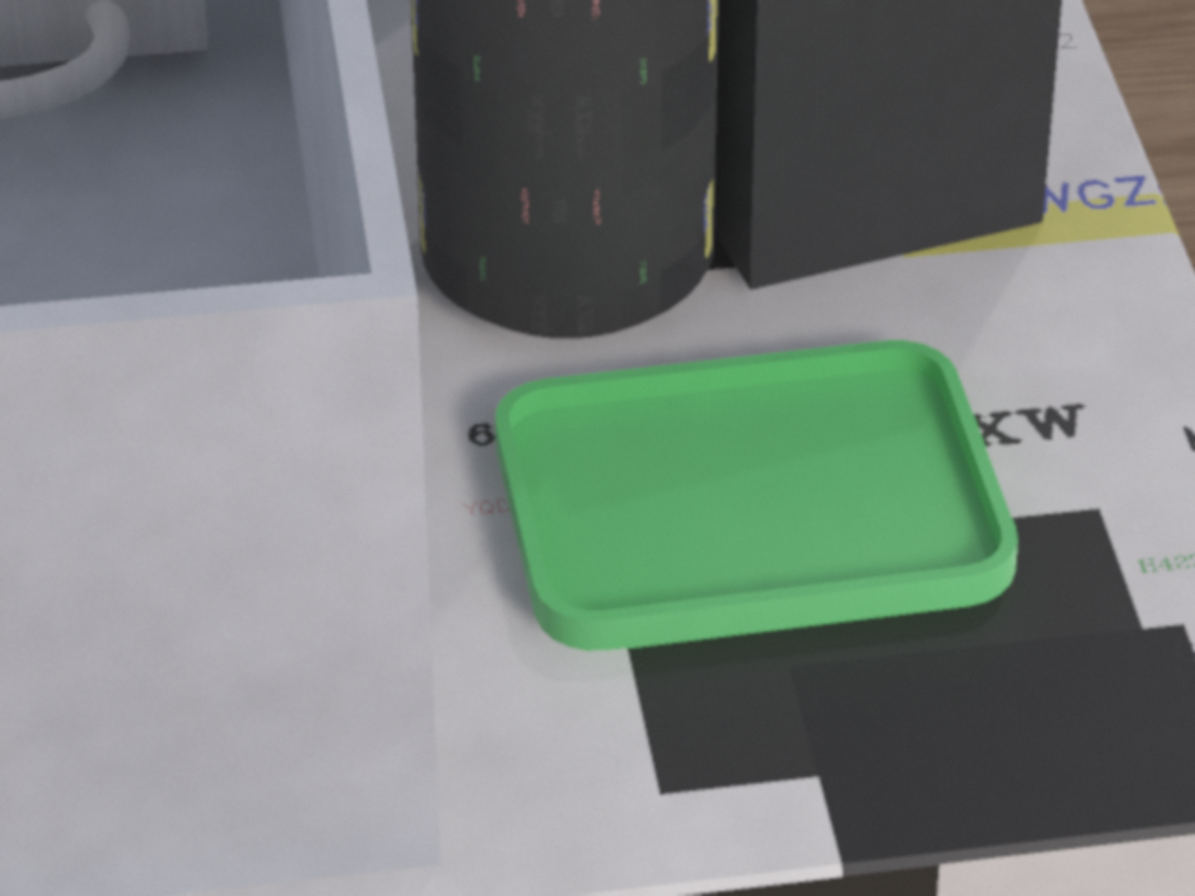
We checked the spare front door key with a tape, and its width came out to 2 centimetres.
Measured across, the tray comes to 12 centimetres.
